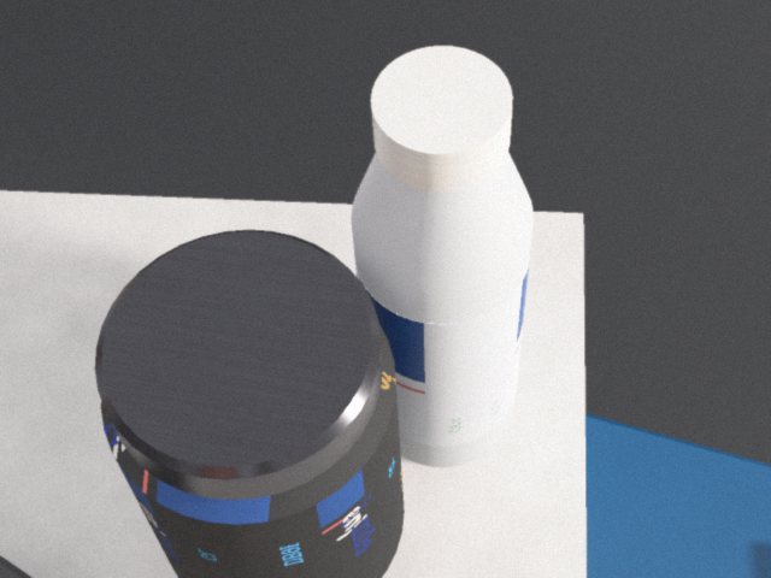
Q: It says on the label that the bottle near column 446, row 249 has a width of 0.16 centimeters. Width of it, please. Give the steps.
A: 0.16 centimeters can't be right, so I'll go by the picture.
Distance from the camera ≈ 30.3 cm
Endpoints: (354, 248), (528, 264)
Apparent size = √((528 − 354)² + (264 − 248)²) = 175 px
Focal length ≈ 1270 px
Real size = distance from the camera × apparent size ÷ focal length = 30.3 × 175 ÷ 1270 = 4.2 cm
